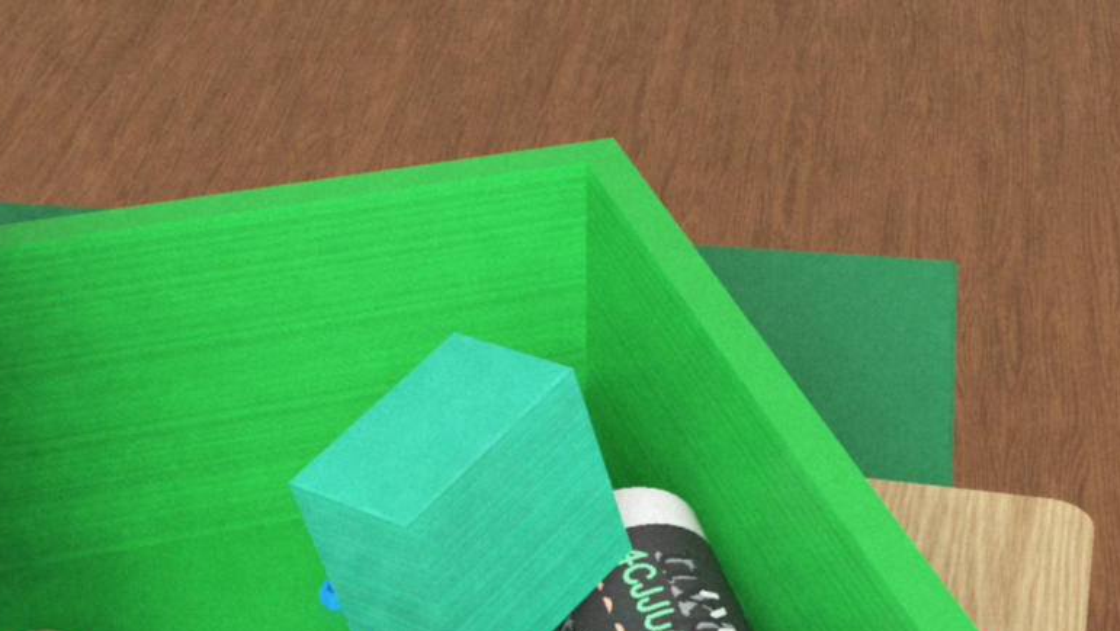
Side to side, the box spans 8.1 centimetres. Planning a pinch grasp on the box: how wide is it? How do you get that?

True size = 8.1 cm (given)
No estimate is needed, so the answer is 8.1 cm.
